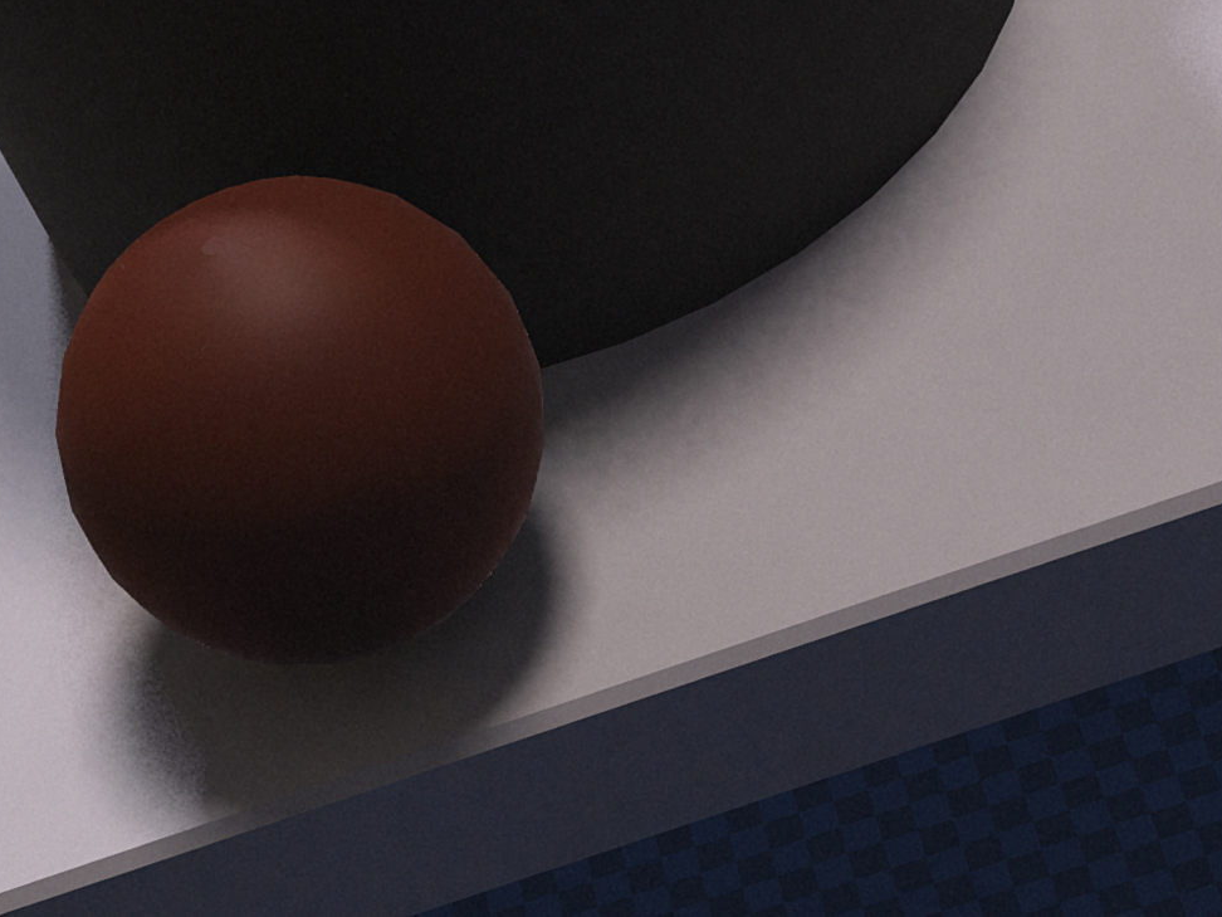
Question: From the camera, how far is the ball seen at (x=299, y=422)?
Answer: 57.7 centimetres

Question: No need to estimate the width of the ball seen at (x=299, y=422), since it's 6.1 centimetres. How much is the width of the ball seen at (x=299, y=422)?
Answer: 6.1 centimetres

